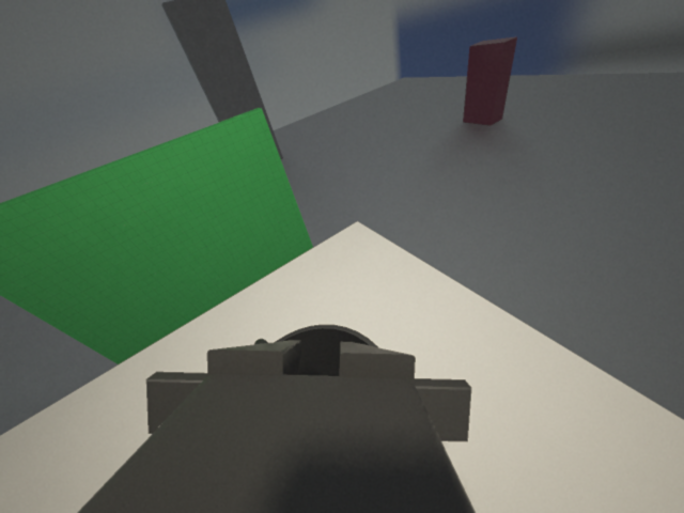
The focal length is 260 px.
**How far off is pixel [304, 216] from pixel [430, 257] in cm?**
106.7 cm

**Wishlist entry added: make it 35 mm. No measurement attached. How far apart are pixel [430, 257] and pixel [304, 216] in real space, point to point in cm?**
106.7 cm

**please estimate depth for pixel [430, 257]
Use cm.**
147.6 cm

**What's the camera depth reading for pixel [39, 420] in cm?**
26.8 cm

